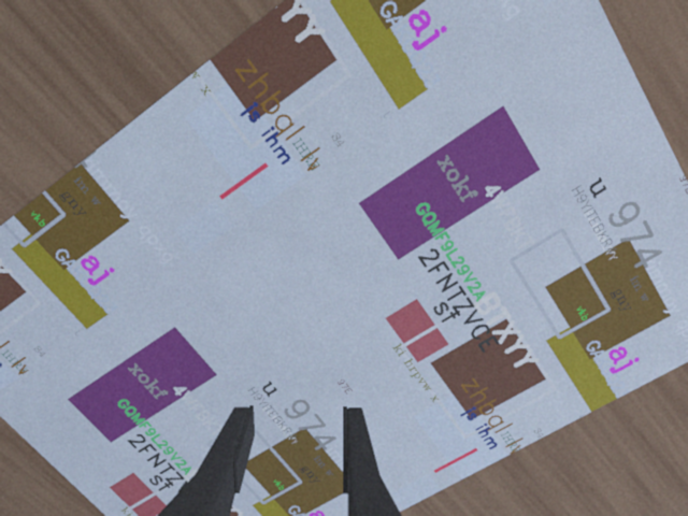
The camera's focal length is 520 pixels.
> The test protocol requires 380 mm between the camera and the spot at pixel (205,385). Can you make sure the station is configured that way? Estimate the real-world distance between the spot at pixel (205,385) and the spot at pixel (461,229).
129 mm
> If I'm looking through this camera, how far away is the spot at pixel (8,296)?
217 mm
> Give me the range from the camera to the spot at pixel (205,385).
230 mm
